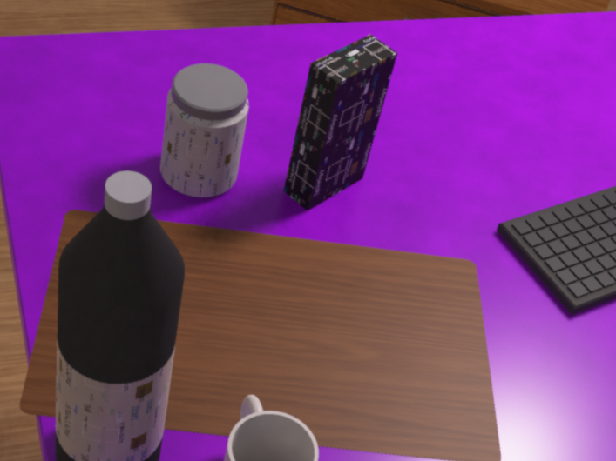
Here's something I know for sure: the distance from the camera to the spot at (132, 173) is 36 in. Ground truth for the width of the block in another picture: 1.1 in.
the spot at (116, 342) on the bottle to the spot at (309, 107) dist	20.6 in
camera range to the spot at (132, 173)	36 in
